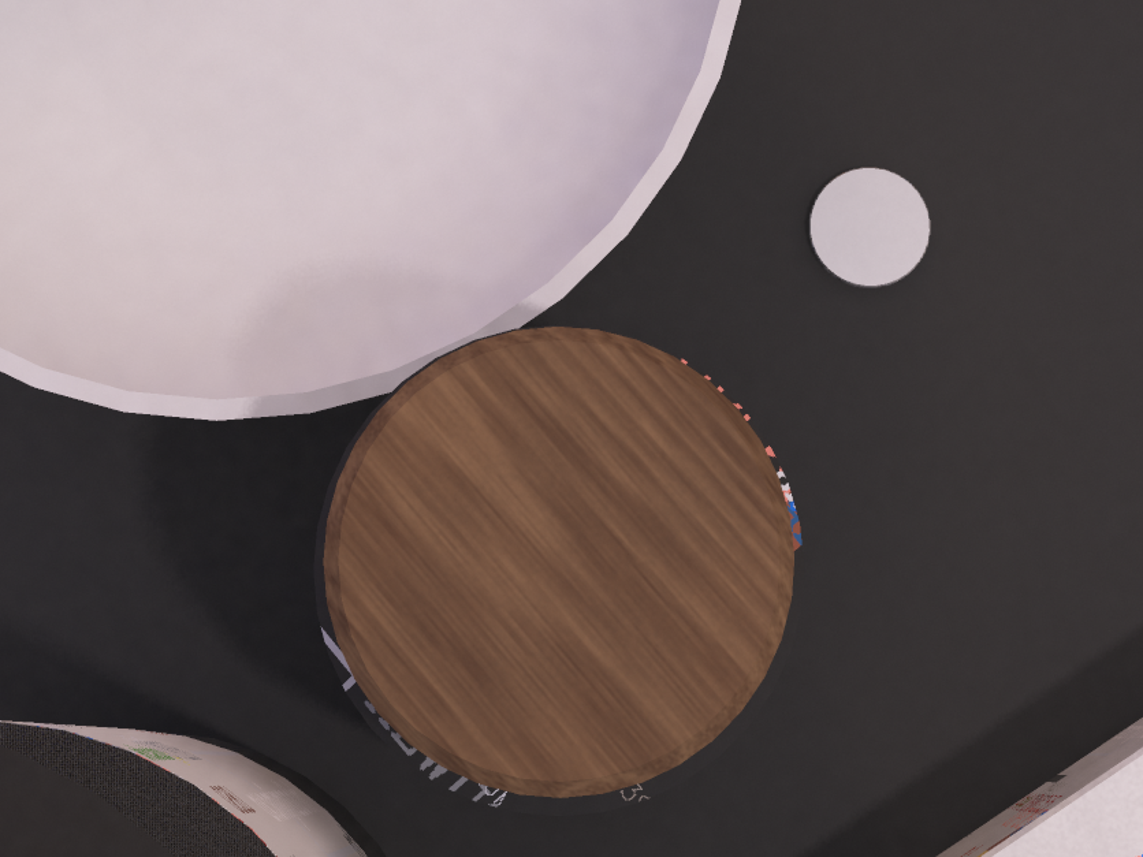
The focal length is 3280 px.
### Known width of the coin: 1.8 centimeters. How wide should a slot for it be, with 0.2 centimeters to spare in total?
2 centimeters

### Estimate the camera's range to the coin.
roughly 49.1 centimeters

